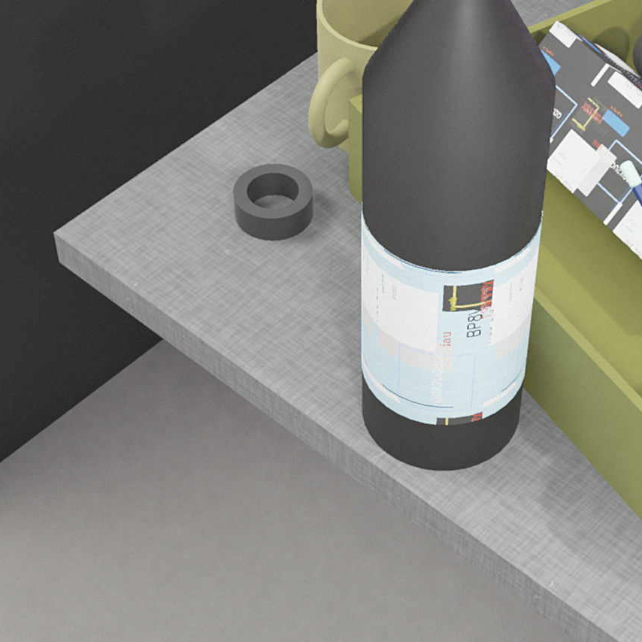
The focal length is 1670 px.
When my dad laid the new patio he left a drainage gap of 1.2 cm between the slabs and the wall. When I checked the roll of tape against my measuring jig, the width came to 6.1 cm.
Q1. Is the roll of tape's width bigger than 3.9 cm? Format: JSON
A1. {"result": true}

